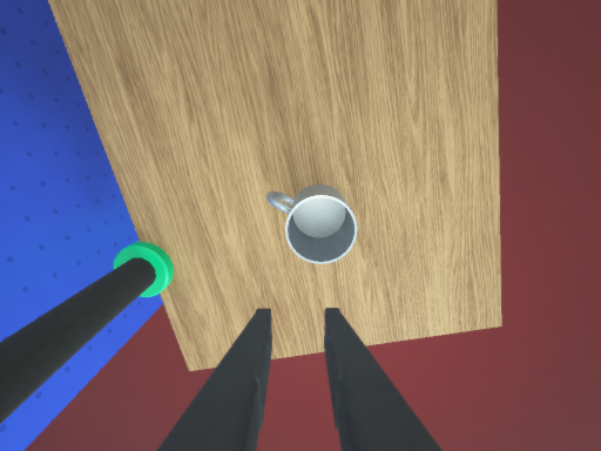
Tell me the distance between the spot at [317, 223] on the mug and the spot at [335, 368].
13.5 in
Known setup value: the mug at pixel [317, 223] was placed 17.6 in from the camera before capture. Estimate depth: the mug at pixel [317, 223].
17.6 in
